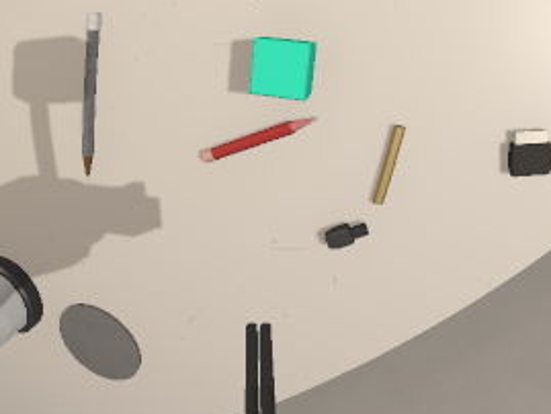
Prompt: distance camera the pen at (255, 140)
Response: 11.8 inches

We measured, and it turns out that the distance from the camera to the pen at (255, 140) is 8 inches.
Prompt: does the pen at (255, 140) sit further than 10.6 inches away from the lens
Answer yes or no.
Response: no

